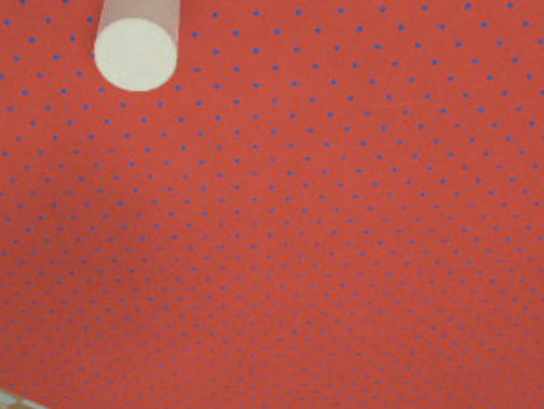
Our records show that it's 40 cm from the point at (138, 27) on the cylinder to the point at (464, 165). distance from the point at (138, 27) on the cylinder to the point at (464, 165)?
40 cm

